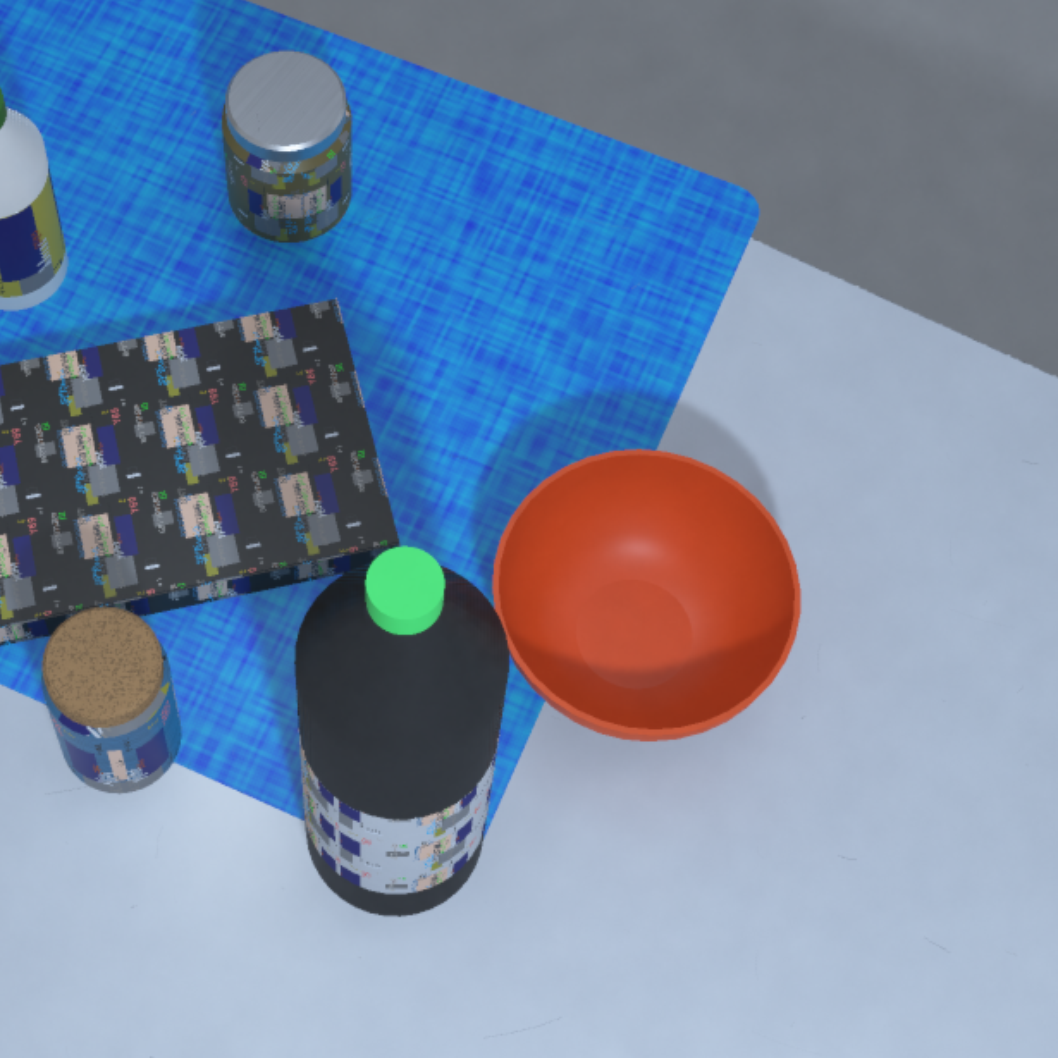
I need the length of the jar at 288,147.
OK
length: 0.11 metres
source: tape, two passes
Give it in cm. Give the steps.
Real span = 11.0 cm (from the question)
There's nothing to calculate: the length is 11.0 cm.
